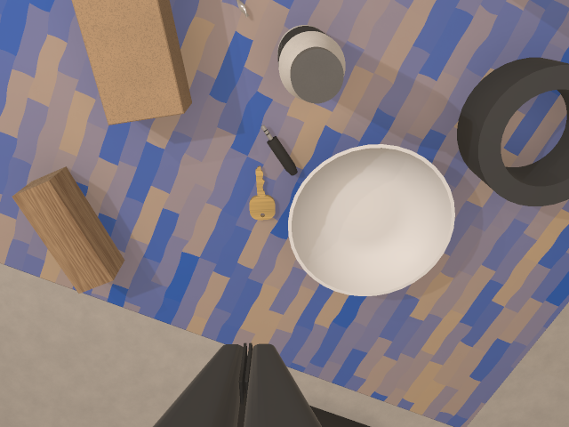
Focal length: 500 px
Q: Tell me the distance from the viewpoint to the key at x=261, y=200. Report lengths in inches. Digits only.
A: 17
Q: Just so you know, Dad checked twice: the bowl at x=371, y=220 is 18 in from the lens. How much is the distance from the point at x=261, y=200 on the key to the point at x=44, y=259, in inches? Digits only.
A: 8
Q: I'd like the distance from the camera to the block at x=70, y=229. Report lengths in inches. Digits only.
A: 16
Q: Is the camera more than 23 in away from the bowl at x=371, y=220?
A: No.
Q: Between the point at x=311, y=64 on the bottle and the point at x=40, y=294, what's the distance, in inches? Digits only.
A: 51
